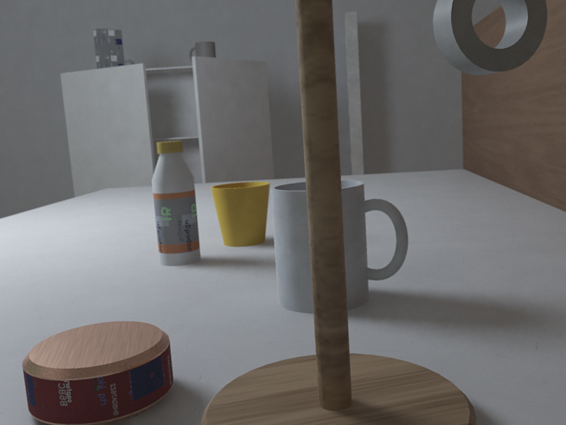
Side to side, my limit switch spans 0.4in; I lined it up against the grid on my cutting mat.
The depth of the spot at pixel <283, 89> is 121.6in.
